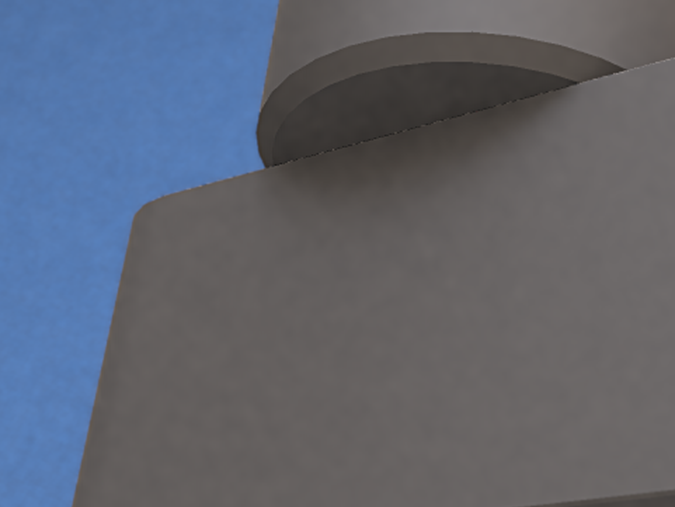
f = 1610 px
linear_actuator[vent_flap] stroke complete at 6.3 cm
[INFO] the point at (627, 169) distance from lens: 21.3 cm.
